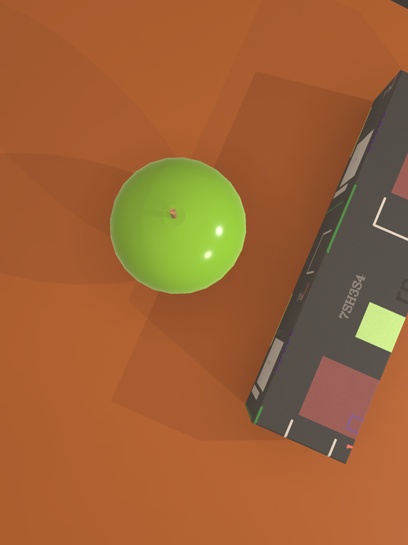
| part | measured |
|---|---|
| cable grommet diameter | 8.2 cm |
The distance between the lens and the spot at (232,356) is 25 cm.
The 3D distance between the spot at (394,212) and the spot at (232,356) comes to 11 cm.
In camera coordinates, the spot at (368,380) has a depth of 21 cm.
